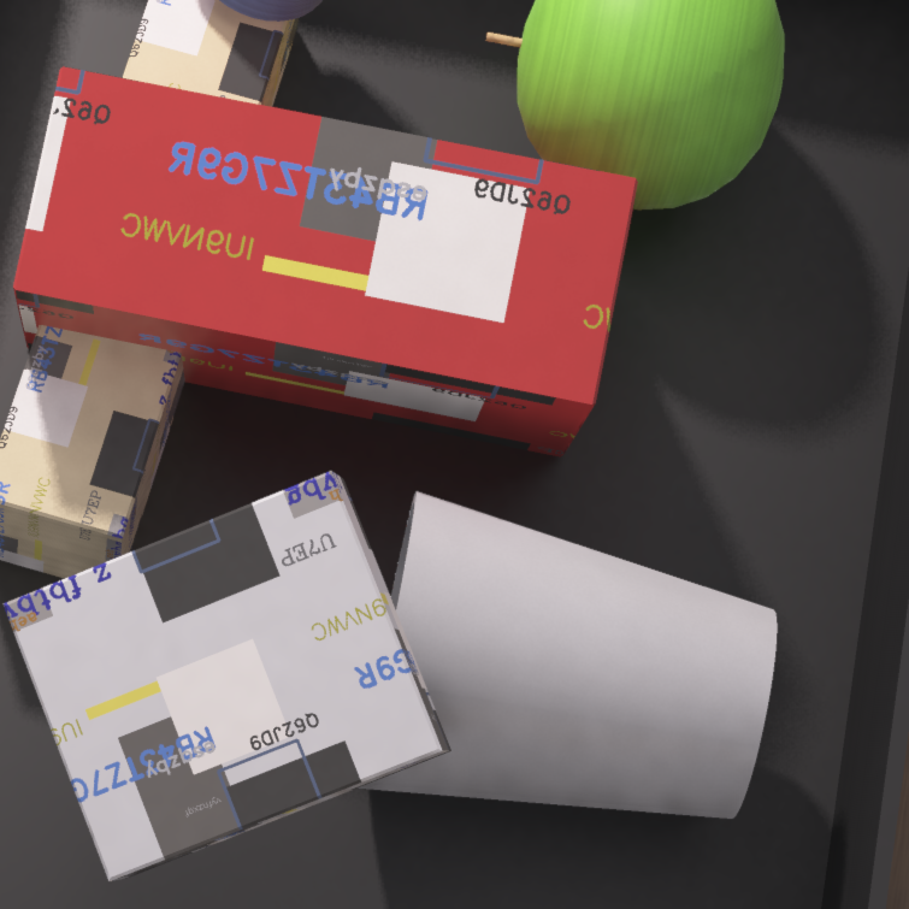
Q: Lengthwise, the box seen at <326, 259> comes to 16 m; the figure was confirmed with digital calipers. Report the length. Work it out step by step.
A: 16 m can't be right, so I'll go by the picture.
Depth ≈ 100.0 cm
Opposite edges: (32, 204), (610, 320)
Apparent span = √((610 − 32)² + (320 − 204)²) = 590 px
Focal length ≈ 3760 px
True span = depth × apparent span ÷ focal length = 100.0 × 590 ÷ 3760 = 15.7 cm
